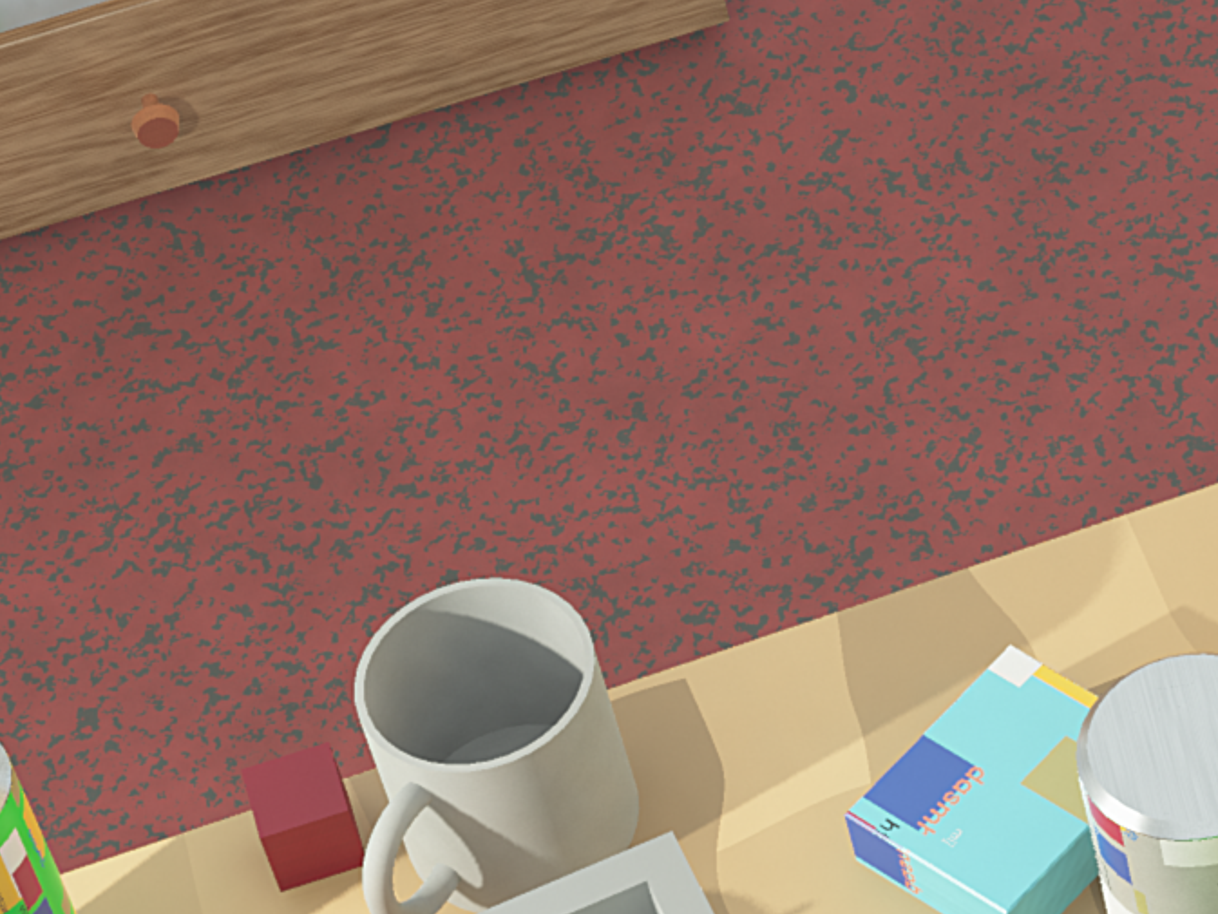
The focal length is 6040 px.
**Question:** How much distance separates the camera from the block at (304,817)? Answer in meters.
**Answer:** Around 2.04 meters

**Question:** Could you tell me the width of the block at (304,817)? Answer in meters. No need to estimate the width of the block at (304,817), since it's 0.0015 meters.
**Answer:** Roughly 0.03 meters. The 0.0015 meters figure must have the wrong number or unit.

